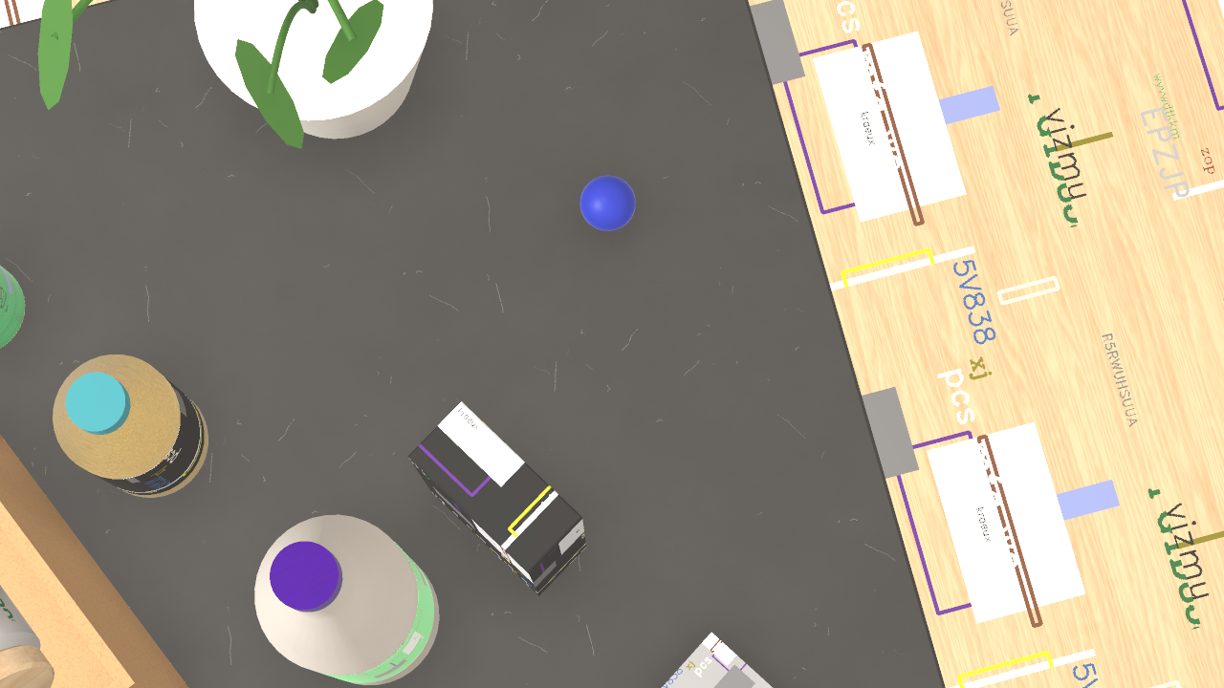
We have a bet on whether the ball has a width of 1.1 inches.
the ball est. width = 1.2 inches
